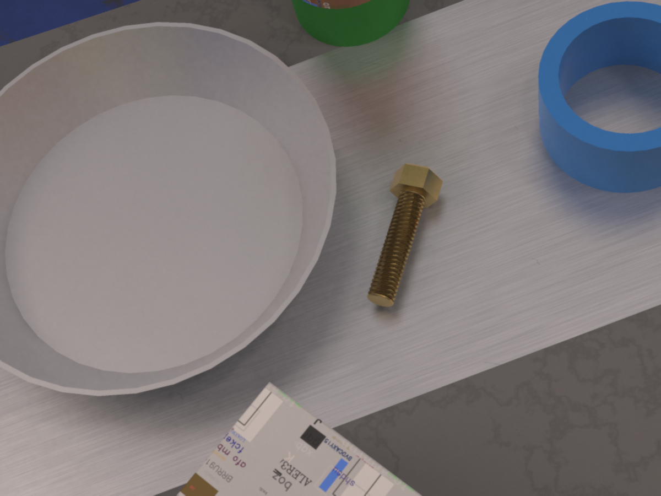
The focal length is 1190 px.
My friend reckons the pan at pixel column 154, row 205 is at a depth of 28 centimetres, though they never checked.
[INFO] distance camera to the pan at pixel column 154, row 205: 72.5 centimetres
